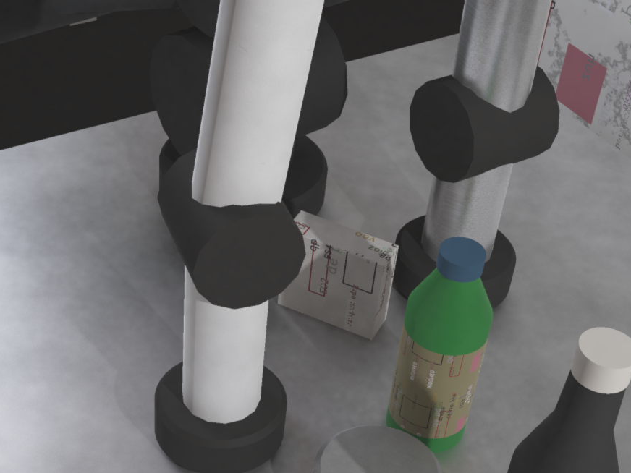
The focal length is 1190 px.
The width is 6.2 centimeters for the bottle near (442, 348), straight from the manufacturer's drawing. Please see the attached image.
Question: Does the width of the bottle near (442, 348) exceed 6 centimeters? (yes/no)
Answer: Yes.

